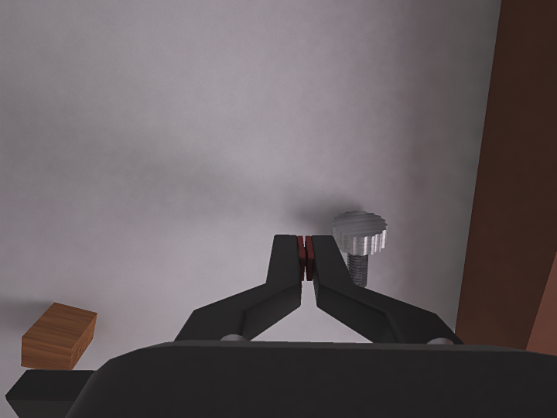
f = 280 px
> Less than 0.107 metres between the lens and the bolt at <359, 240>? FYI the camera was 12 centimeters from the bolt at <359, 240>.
no
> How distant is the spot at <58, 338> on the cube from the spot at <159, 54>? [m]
0.148
